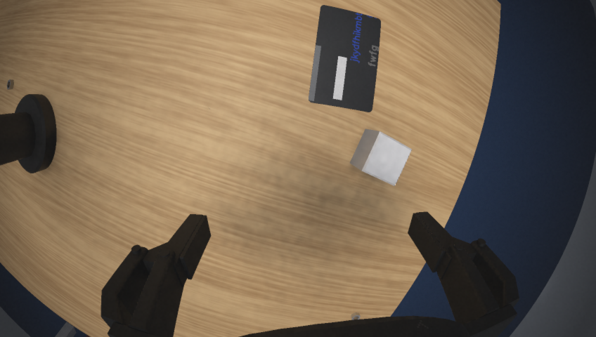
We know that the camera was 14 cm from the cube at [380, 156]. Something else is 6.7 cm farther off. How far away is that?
20.7 cm

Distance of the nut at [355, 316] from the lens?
Around 19.9 cm

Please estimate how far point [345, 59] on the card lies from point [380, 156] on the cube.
Around 7.1 cm

